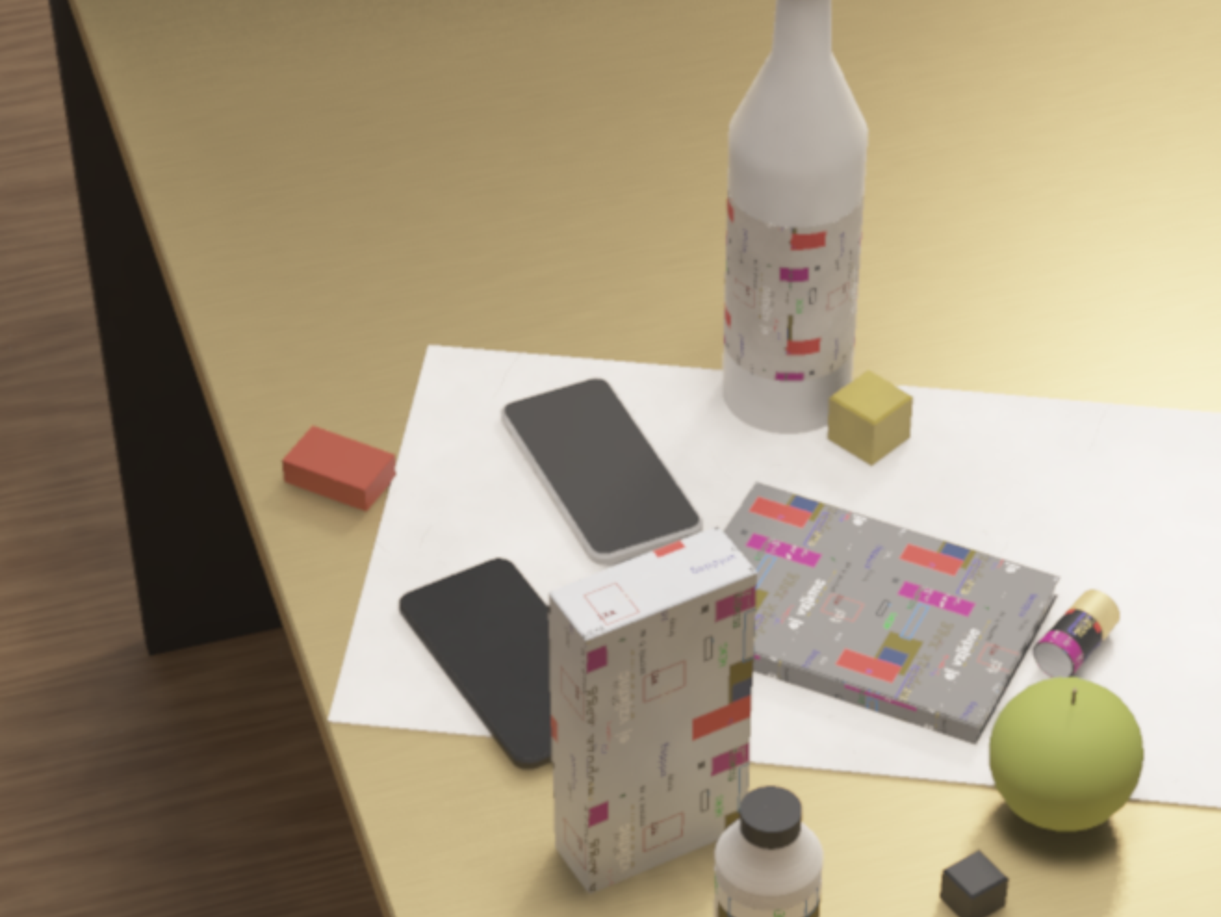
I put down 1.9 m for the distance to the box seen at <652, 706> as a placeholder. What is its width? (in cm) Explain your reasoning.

Depth ≈ 167.3 cm
Edge pixels: (551, 713), (749, 708)
Apparent size = √((749 − 551)² + (713 − 708)²) = 198 px
Focal length ≈ 3380 px
True size = depth × apparent size / focal length = 167.3 × 198 / 3380 = 9.8 cm
